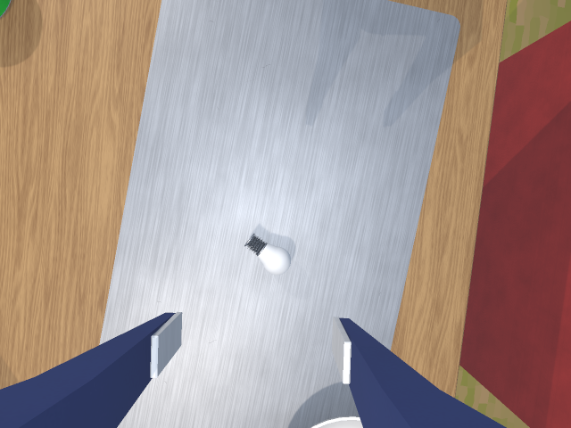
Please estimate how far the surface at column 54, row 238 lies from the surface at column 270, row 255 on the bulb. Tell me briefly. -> My estimate is 8.8 inches.
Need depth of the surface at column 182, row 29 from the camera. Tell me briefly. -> The surface at column 182, row 29 sits about 13.7 inches away.
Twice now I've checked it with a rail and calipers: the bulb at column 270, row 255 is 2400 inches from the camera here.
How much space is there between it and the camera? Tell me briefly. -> About 13.3 inches, going by the photo. Is 2400 inches a typo?
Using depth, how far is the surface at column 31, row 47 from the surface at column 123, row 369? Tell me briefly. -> Close to 15.2 inches.
